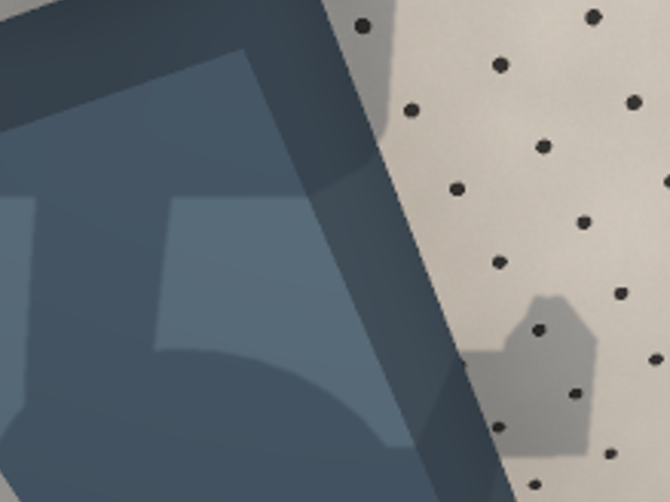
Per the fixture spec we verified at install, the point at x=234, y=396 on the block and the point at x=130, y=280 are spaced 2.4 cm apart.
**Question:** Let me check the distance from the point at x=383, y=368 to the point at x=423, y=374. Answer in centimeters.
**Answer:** about 3.2 cm

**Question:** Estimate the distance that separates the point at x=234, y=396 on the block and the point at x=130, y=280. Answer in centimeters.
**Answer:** 2.4 cm

